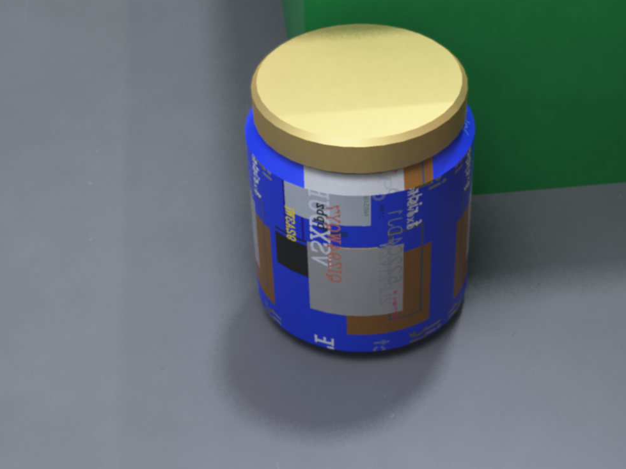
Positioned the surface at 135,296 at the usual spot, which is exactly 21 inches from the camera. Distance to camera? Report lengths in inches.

21 inches

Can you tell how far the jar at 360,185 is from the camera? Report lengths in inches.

about 18 inches

